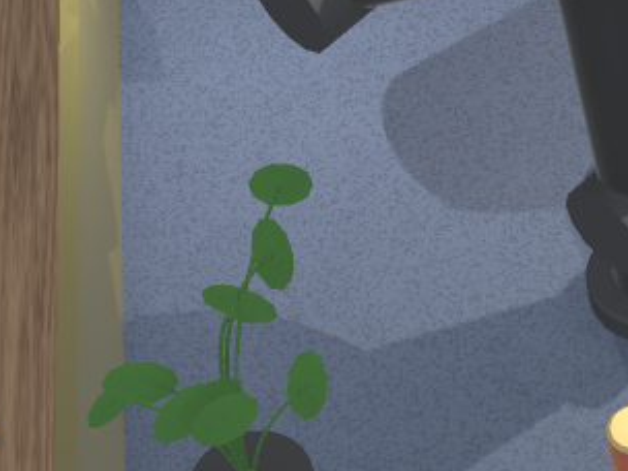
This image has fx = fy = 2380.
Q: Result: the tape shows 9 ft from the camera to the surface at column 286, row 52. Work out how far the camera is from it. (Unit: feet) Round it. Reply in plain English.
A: The surface at column 286, row 52 is at a depth of 9 ft.
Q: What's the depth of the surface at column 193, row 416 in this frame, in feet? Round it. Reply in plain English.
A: The range from the camera to the surface at column 193, row 416 is 7 ft.
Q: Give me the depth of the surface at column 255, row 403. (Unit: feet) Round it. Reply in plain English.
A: The surface at column 255, row 403 sits 7 ft from the camera.
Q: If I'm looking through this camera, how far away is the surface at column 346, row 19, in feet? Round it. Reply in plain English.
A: The range from the camera to the surface at column 346, row 19 is 7 ft.
